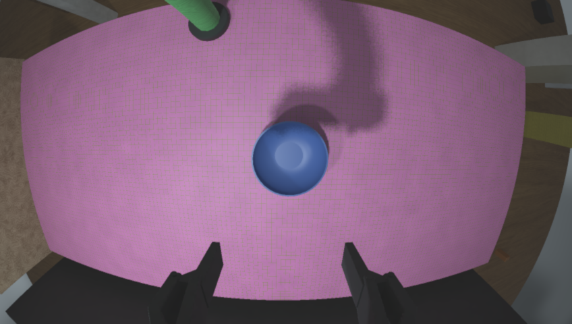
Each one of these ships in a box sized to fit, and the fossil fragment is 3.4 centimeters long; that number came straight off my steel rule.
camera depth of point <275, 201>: 49.9 centimeters
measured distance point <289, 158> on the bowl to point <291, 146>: 2.6 centimeters
